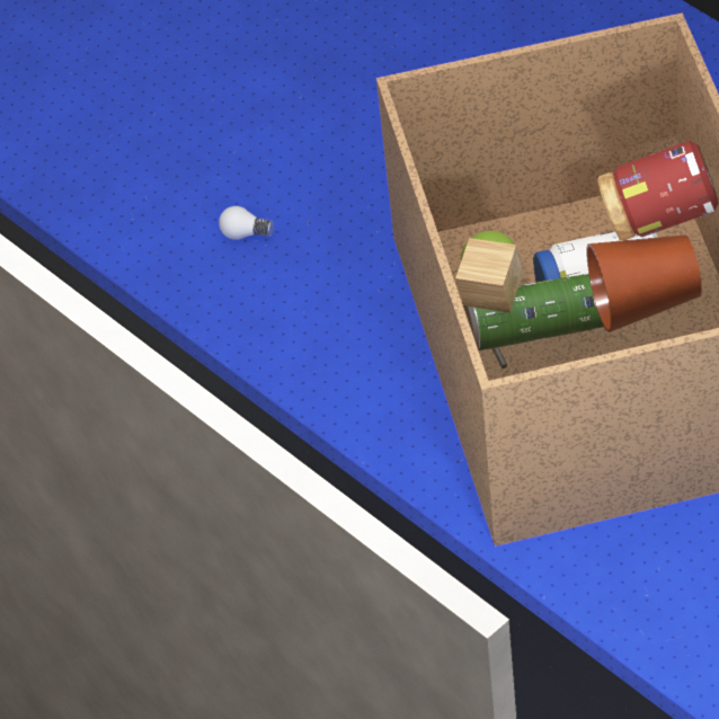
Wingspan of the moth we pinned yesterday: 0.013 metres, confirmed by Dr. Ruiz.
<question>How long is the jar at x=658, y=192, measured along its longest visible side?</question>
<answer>~0.1 metres.</answer>
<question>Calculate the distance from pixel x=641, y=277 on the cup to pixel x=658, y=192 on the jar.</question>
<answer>~0.08 metres.</answer>
